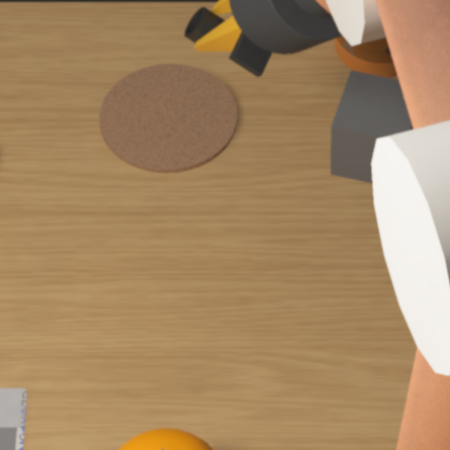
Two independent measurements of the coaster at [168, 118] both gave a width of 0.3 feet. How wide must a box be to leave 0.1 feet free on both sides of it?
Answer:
0.5 feet
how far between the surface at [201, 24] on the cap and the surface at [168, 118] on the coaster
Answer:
About 0.6 feet
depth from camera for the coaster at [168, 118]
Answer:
About 5.9 feet
